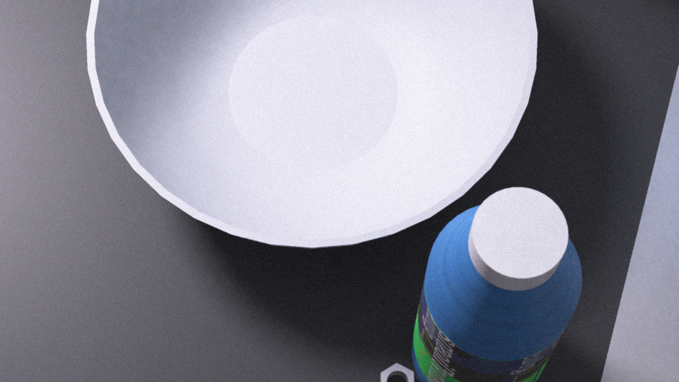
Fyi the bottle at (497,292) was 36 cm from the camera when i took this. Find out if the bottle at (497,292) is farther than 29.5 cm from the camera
yes
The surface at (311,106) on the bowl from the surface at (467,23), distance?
5.4 cm
